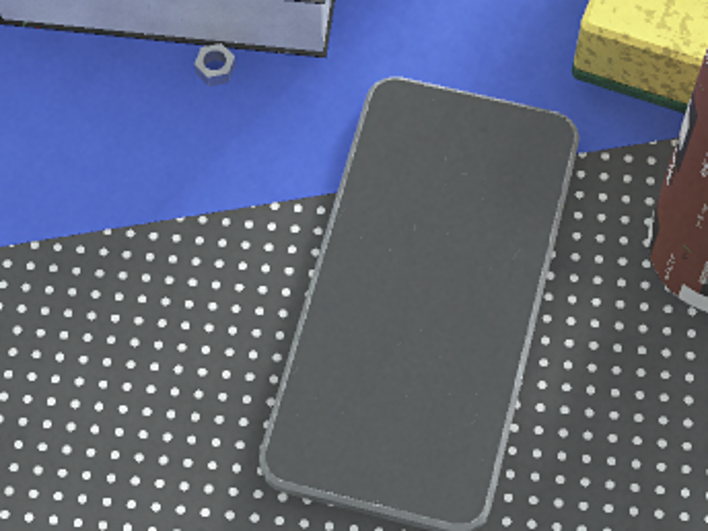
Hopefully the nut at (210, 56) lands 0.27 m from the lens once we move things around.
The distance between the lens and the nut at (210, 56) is 0.666 m.
